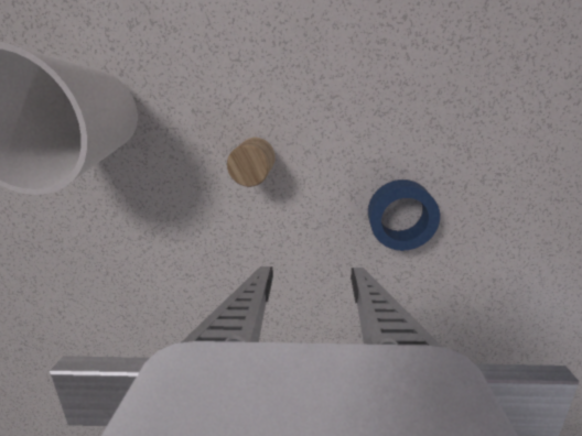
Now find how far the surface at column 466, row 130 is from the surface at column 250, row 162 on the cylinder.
About 14.4cm
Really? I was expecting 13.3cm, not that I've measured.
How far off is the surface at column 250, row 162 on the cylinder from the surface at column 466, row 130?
About 14.4cm
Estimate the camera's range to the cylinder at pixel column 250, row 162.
About 22.7cm
